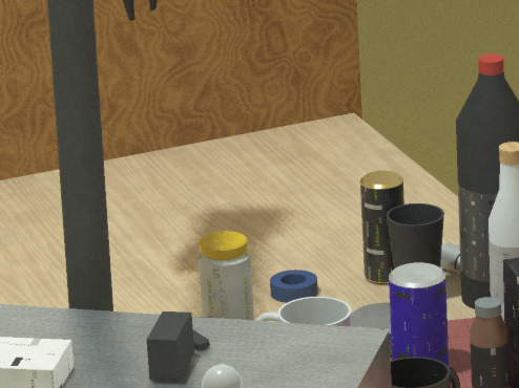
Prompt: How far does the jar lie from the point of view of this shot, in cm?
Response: 402

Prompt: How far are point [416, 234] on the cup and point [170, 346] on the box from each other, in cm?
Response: 75

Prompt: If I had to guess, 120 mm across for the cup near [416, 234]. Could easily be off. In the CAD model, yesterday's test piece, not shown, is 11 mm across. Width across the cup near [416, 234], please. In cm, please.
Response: 6

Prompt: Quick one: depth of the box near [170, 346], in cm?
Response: 347

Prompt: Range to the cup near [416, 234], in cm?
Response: 417

